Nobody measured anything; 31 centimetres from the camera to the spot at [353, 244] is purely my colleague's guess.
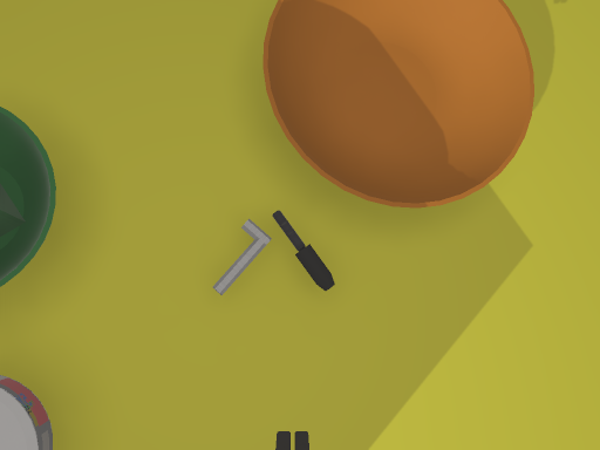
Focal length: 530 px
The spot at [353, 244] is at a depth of 35.9 centimetres.
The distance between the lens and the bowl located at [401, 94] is 37.9 centimetres.
